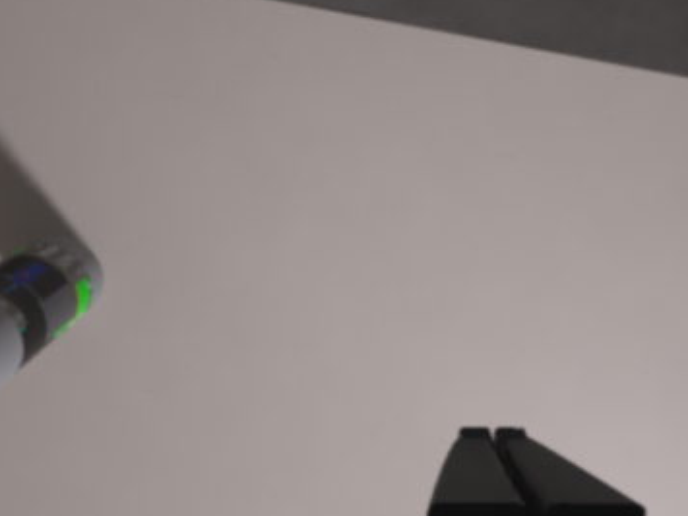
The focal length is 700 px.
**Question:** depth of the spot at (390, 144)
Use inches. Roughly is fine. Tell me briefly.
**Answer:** It's about 13 inches away.

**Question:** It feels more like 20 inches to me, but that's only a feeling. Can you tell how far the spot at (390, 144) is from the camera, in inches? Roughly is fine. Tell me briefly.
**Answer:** Roughly 13 inches from the viewpoint.

